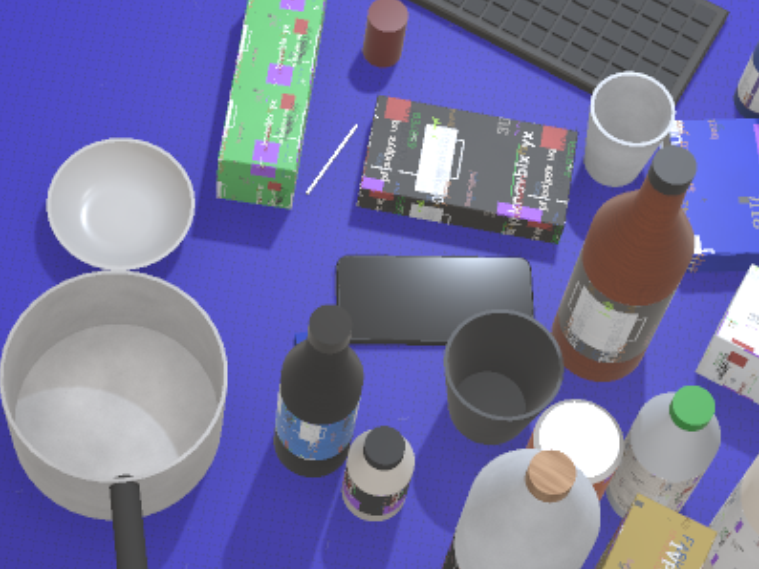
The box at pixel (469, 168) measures 0.1 meters across.
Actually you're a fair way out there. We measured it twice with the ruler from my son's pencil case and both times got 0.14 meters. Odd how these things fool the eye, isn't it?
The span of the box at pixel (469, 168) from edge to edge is 0.14 meters.
